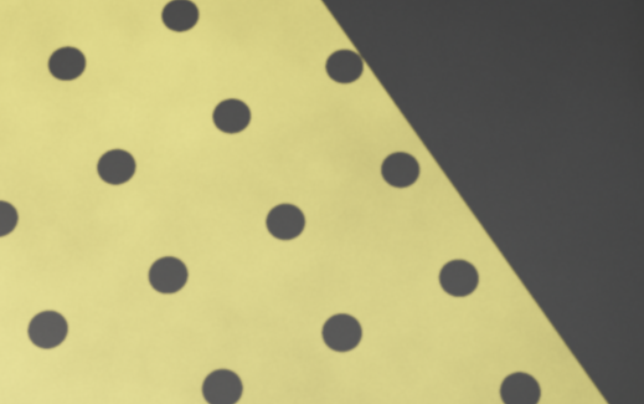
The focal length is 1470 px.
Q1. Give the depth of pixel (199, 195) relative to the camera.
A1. around 46.9 cm

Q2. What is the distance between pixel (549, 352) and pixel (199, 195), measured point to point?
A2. around 12 cm

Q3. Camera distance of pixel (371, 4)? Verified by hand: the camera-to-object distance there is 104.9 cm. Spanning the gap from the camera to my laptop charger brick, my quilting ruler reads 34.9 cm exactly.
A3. 104.9 cm

